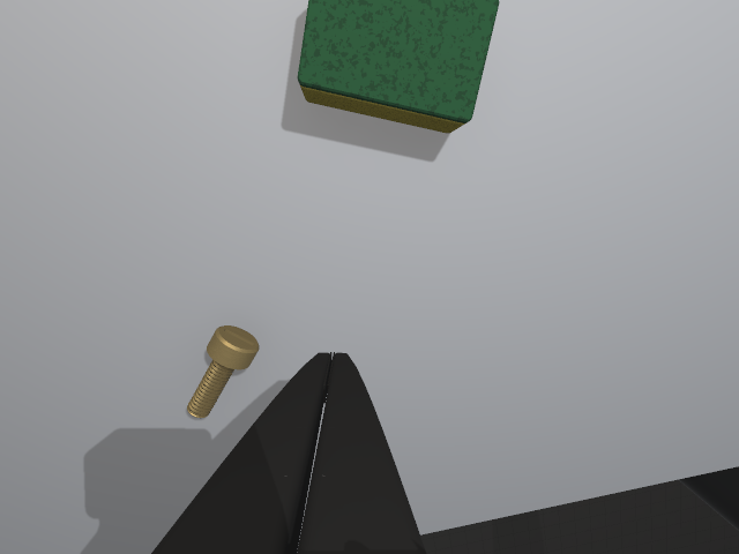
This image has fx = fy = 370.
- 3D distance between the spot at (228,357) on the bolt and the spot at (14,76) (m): 0.207
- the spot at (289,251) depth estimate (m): 0.25
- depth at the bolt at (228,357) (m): 0.231
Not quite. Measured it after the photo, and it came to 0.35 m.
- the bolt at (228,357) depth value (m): 0.35
